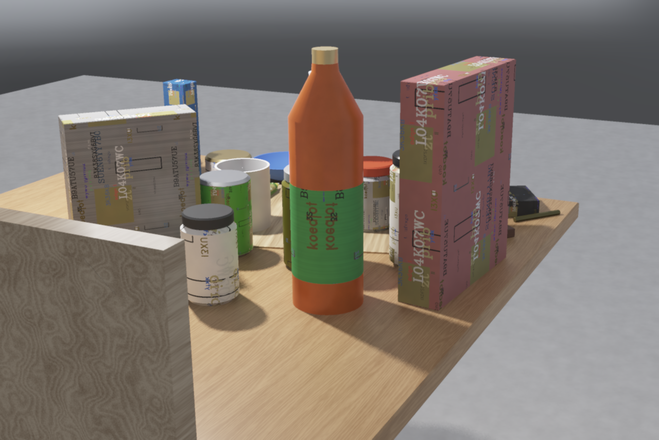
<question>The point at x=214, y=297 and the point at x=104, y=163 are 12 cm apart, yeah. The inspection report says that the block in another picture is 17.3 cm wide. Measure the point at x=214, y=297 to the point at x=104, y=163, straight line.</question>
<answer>It comes to 12 cm.</answer>
